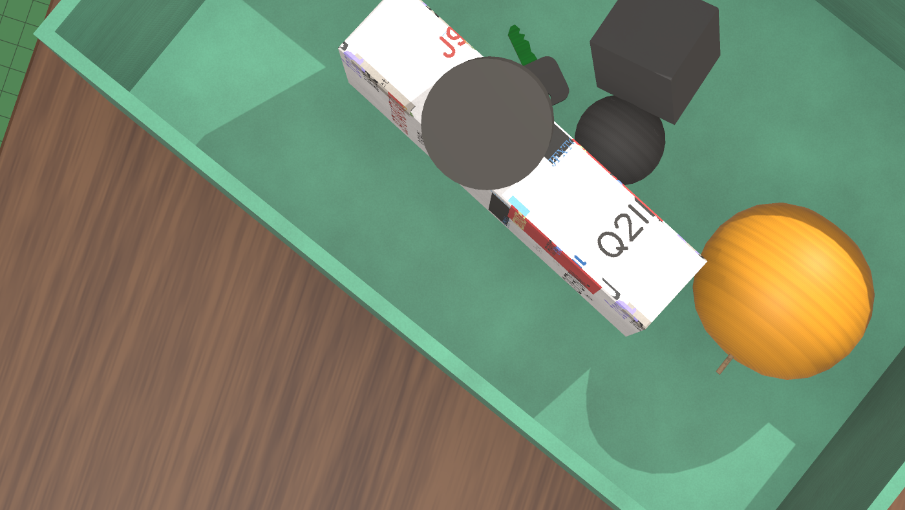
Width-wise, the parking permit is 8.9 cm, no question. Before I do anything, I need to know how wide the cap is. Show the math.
Depth ≈ 81.0 cm
Edge pixels: (440, 170), (535, 75)
Apparent span = √((535 - 440)² + (170 - 75)²) = 134 px
Focal length ≈ 1930 px
Real span = depth · apparent span / focal length = 81.0 · 134 / 1930 = 5.6 cm
